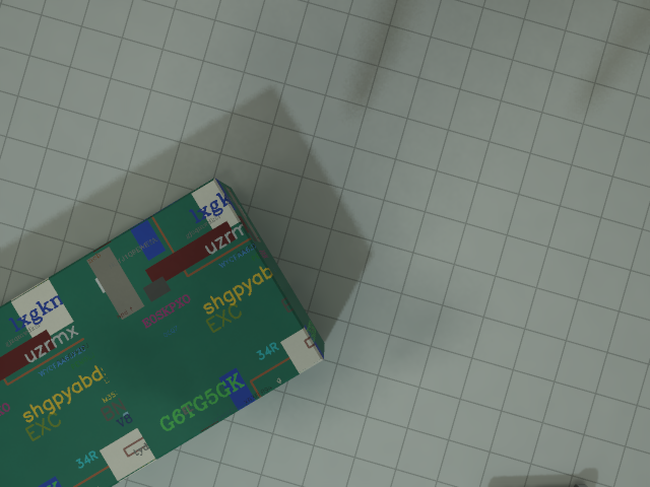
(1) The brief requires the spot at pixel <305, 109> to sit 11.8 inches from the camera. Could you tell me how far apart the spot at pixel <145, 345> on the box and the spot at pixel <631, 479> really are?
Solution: 8.1 inches
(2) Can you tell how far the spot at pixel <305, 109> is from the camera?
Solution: 10.1 inches
